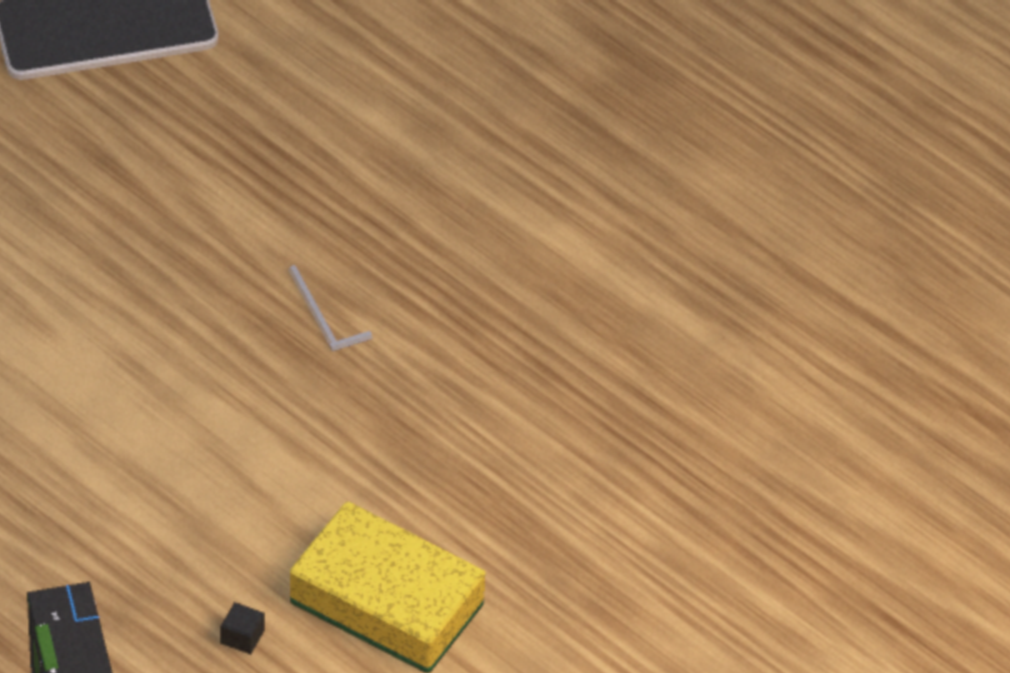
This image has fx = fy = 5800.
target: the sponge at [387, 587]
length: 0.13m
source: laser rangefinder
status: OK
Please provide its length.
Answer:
0.13m end to end.
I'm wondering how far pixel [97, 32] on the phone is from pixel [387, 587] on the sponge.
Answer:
I get 0.63m.
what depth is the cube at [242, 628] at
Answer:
It's 4.27m away.
